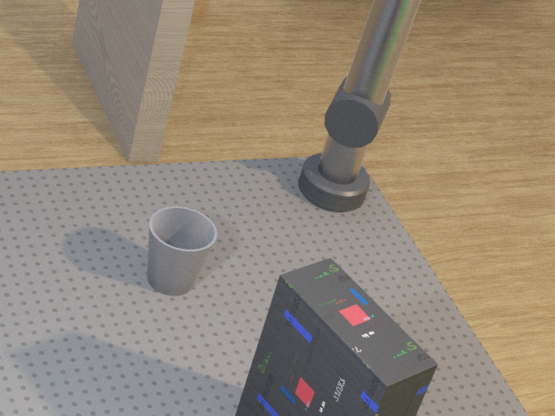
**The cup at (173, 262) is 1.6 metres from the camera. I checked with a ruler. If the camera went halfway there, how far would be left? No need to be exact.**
That would be 0.8 metres.

